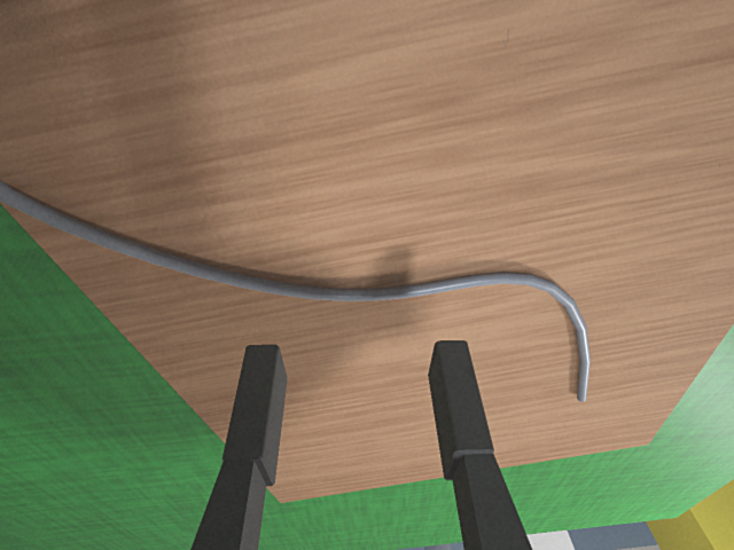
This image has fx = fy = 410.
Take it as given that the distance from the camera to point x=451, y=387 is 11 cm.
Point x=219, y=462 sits 28.8 cm from the camera.
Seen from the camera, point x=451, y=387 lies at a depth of 11 cm.
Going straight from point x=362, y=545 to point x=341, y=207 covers 45.5 cm.
